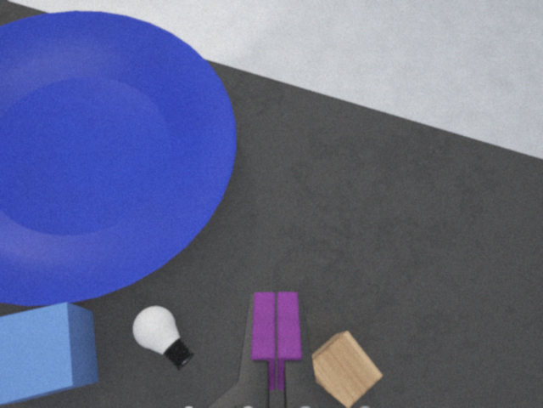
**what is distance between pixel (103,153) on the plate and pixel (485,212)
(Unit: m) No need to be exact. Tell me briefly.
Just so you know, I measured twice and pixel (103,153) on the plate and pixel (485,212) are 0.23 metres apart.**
Pixel (103,153) on the plate and pixel (485,212) are 0.23 metres apart.

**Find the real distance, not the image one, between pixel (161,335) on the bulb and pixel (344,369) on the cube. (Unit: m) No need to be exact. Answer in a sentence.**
In the real scene, pixel (161,335) on the bulb and pixel (344,369) on the cube are separated by 0.08 metres, point to point.

